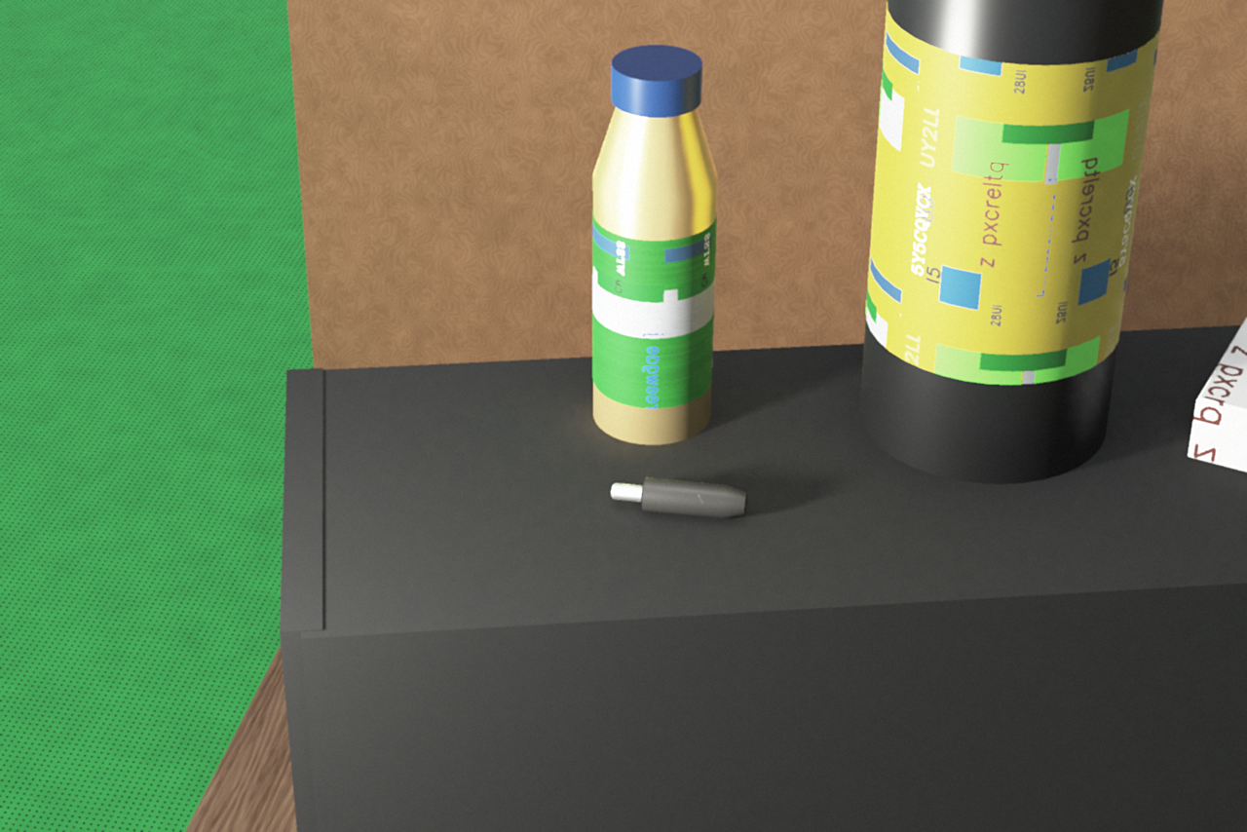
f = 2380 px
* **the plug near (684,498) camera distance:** 31.3 in
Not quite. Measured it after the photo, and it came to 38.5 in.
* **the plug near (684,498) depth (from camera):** 38.5 in
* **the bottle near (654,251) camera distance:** 38.7 in
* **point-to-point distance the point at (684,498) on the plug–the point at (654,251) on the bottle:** 4 in
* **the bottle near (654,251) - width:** 2 in
